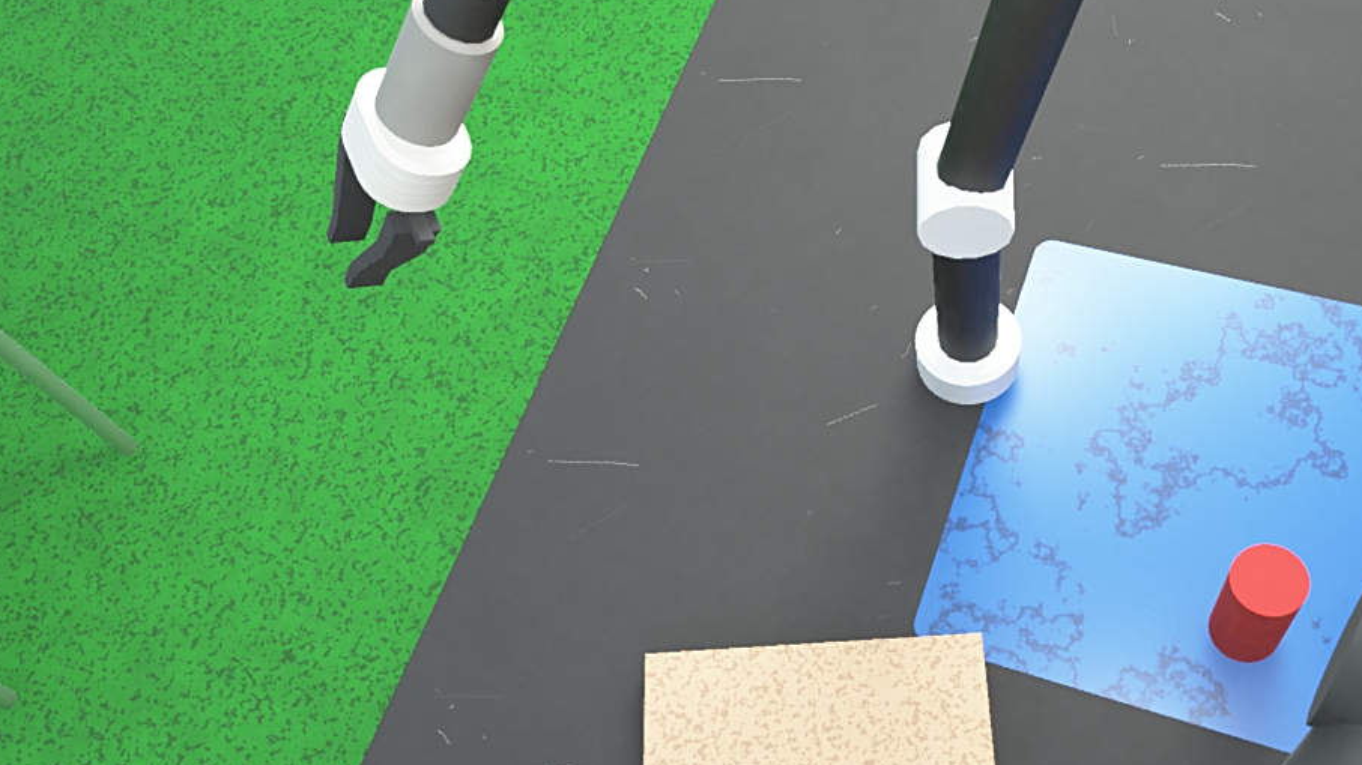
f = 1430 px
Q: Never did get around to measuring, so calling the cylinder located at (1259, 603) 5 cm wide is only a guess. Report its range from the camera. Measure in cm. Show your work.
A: Physical span ~ 3.9 cm
Edges: (1223, 586), (1291, 620)
Apparent span = sqrt((1291 - 1223)**2 + (620 - 586)**2) = 76 px
Depth = focal length * physical span / apparent span = 1430 * 3.9 / 76 = 73.4 cm
